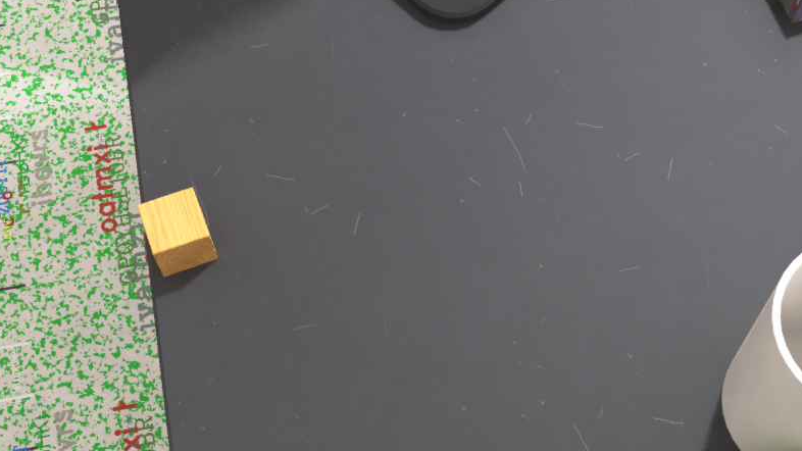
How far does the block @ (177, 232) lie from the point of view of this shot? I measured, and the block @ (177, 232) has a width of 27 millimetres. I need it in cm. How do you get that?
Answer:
Actual size ~ 2.7 cm, as given
Edge pixels: (149, 241), (205, 222)
Size in pixels = sqrt((205 - 149)**2 + (241 - 222)**2) = 59 px
Focal length ~ 1350 px
Distance from the camera = focal length * actual size / size in pixels = 1350 * 2.7 / 59 = 61.8 cm
